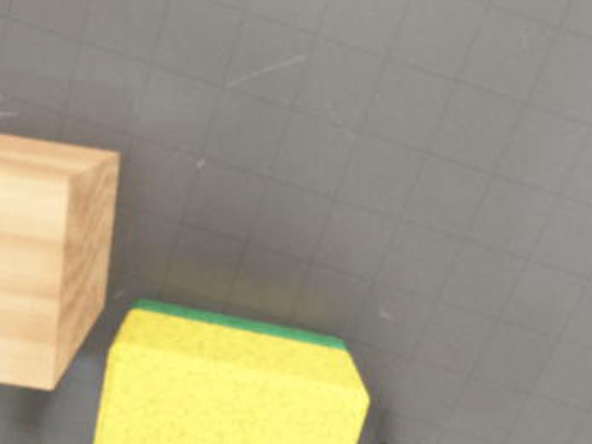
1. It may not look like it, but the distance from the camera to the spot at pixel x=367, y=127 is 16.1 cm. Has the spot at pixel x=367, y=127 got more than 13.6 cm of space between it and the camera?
yes
